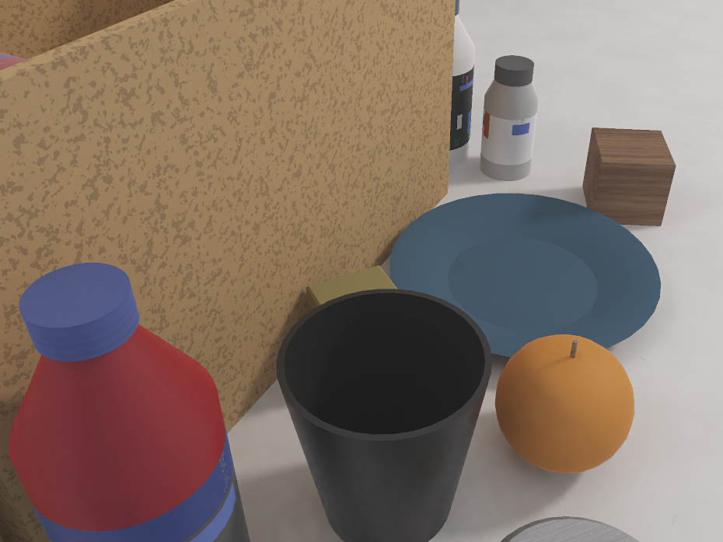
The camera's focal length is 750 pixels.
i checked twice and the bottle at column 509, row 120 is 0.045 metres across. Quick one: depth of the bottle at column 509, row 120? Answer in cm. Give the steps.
Real span = 4.5 cm, as given
Edges: (482, 116), (535, 120)
Span in the image = sqrt((535 - 482)^2 + (120 - 116)^2) = 53 px
Distance from the camera = focal length * real span / span in the image = 750 * 4.5 / 53 = 63.7 cm
